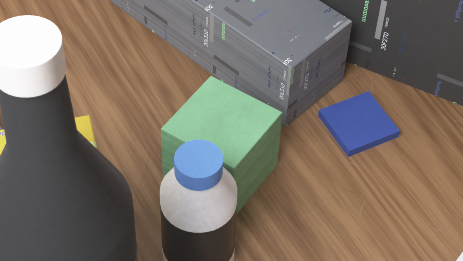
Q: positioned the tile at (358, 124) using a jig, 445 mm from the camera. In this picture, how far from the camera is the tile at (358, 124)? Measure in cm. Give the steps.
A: Depth ≈ 44.5 cm (given)
Answer: 44.5 cm
